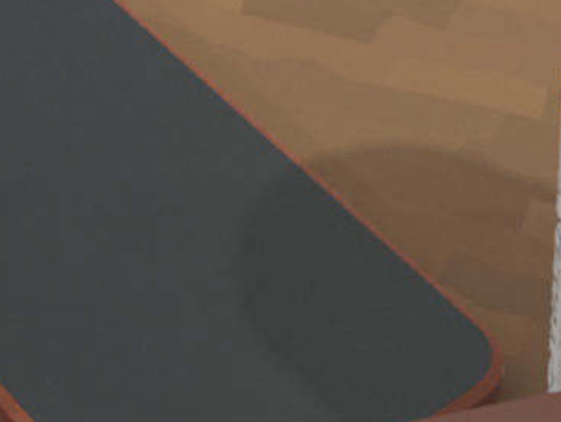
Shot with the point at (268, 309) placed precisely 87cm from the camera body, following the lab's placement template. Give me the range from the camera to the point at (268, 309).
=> 87cm.
